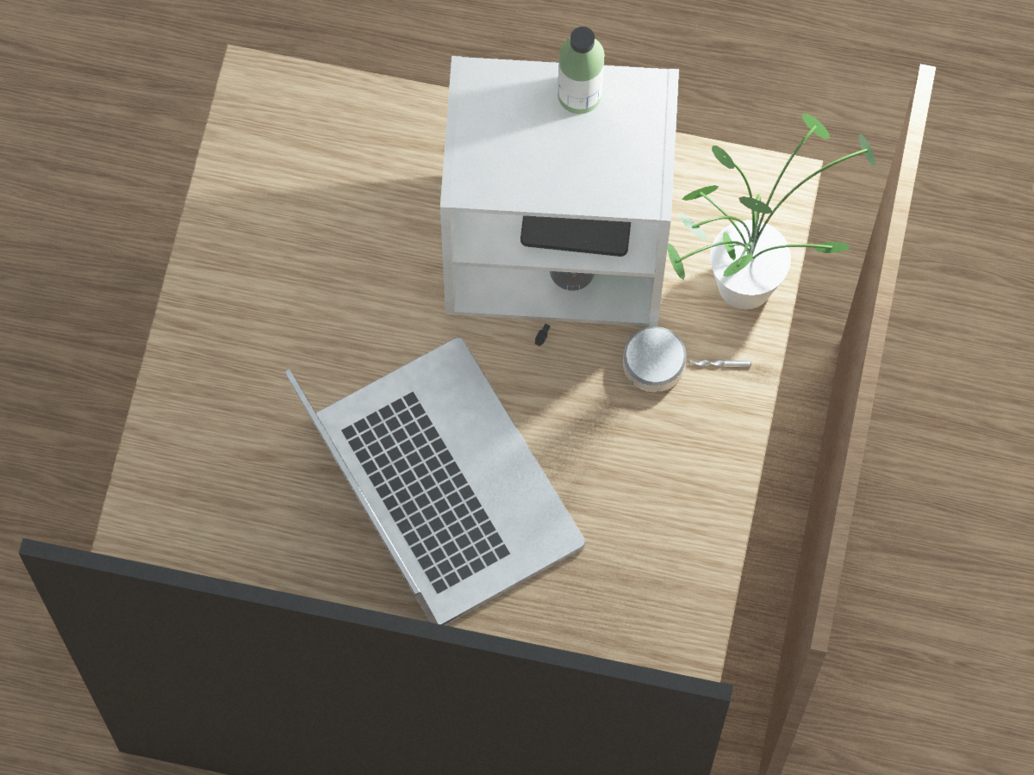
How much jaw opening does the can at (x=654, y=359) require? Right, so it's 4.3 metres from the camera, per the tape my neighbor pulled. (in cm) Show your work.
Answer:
Depth = 430.0 cm (your figure)
Edge pixels: (623, 359), (686, 359)
Size in the image = 686 - 623 = 63 px
Focal length ≈ 3180 px
Actual size = depth × size in the image / focal length = 430.0 × 63 / 3180 = 8.5 cm
